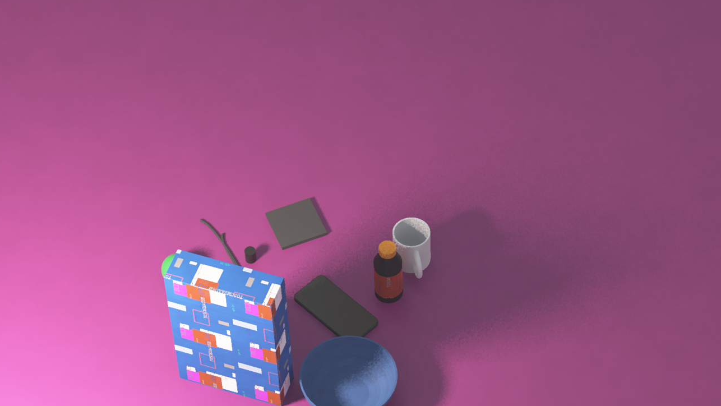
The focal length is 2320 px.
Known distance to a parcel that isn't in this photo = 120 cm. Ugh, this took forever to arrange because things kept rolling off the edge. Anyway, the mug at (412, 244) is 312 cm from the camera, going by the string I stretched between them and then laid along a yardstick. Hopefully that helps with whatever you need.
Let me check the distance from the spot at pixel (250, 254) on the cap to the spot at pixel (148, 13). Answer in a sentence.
The Euclidean distance from the spot at pixel (250, 254) on the cap to the spot at pixel (148, 13) measures 49 cm.
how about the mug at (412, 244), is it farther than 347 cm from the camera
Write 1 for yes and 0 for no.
0
